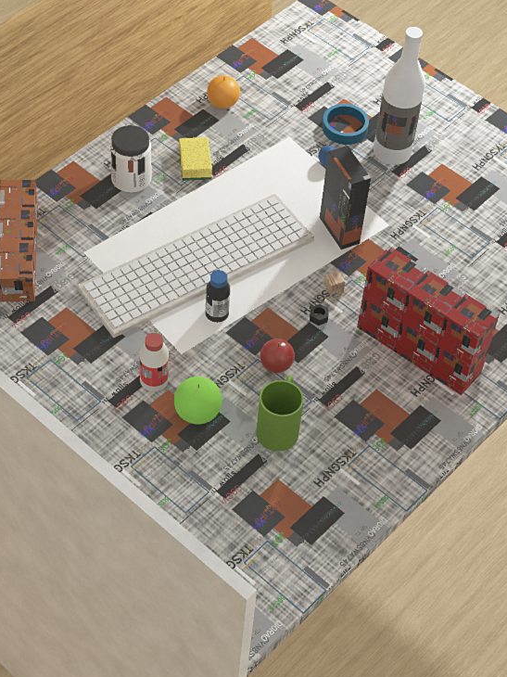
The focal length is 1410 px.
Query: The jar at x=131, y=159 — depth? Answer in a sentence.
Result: The range from the camera to the jar at x=131, y=159 is 8.6 feet.
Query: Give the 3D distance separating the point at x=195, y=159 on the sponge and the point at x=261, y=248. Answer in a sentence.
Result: Measured point to point, the point at x=195, y=159 on the sponge and the point at x=261, y=248 are 0.8 feet apart.
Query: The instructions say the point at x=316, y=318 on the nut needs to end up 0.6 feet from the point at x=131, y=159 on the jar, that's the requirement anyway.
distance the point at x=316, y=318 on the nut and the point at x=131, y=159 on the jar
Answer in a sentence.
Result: The vector from the point at x=316, y=318 on the nut to the point at x=131, y=159 on the jar has a length of 1.5 feet.
